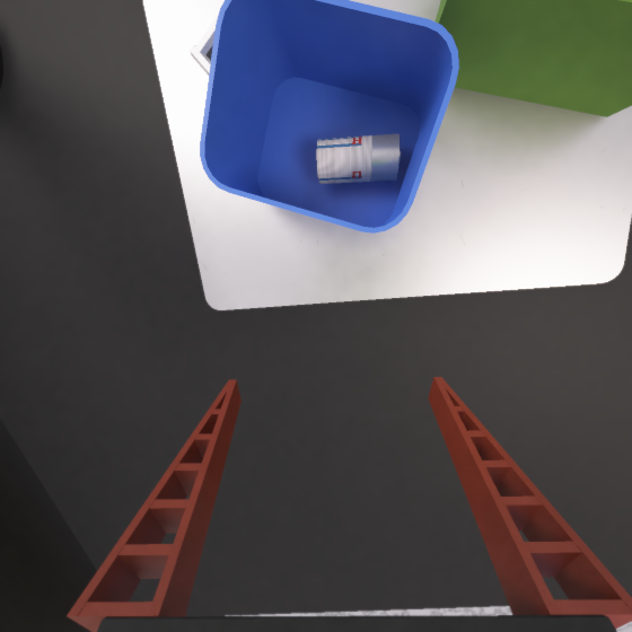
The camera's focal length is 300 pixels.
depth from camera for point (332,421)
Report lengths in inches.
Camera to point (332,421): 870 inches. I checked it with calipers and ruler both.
870 inches can't be right. It looks like about 10.5 inches.

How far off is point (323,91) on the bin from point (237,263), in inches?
5.2 inches

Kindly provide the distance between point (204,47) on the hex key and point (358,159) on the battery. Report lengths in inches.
5.1 inches

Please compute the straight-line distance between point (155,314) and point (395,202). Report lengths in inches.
8.8 inches

